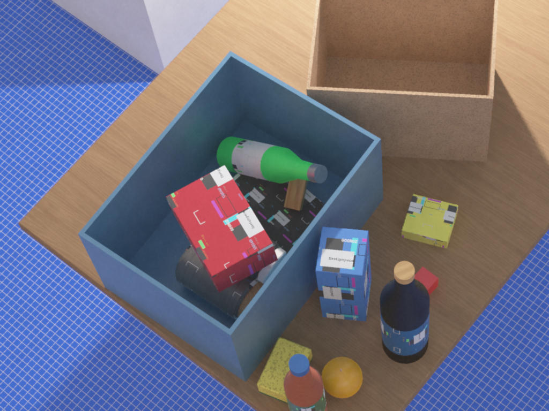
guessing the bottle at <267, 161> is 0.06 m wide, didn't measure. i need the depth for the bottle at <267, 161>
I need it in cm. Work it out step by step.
Actual size ≈ 5.9 cm
Opposite edges: (268, 180), (276, 146)
Size in pixels = √((276 − 268)² + (180 − 146)²) = 35 px
Focal length ≈ 1430 px
Depth = focal length × actual size ÷ size in pixels = 1430 × 5.9 ÷ 35 = 241.1 cm
